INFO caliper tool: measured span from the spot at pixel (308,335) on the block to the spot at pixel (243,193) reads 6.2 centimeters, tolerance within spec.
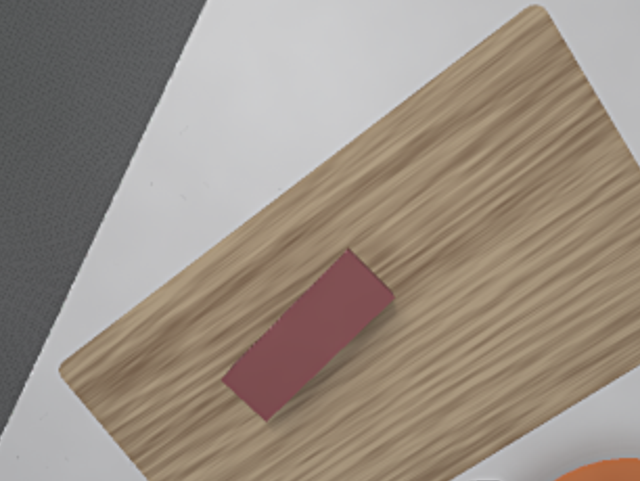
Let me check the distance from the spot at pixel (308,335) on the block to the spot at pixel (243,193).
6.2 centimeters.
